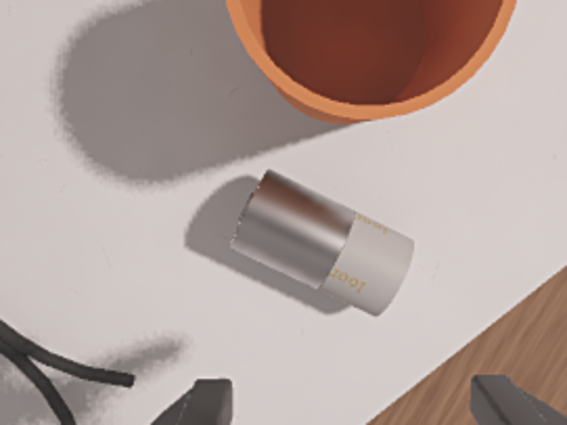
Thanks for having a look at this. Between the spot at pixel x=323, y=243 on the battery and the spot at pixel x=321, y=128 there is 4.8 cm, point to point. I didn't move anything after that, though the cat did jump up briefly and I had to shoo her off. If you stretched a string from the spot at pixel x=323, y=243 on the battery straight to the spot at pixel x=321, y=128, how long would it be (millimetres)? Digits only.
48
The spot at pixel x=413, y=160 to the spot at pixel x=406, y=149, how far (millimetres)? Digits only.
5
